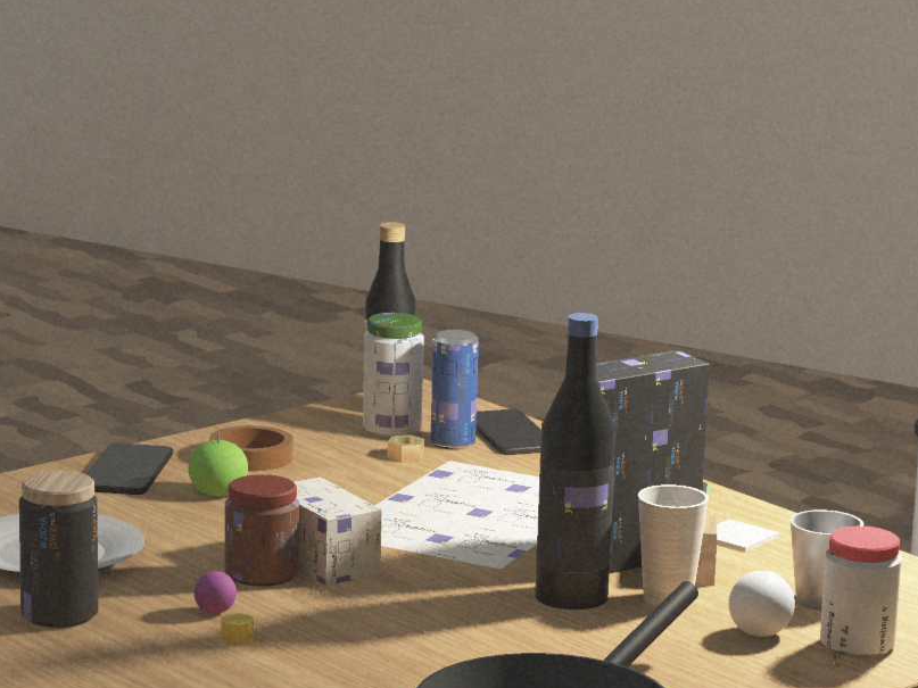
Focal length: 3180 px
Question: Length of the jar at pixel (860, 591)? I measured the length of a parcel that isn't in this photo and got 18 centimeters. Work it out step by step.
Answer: Depth ~ 316.0 cm
Endpoints: (855, 656), (865, 527)
Size in pixels = sqrt((865 - 855)**2 + (656 - 527)**2) = 129 px
Physical size = depth * size in pixels / focal length = 316.0 * 129 / 3180 = 12.8 cm
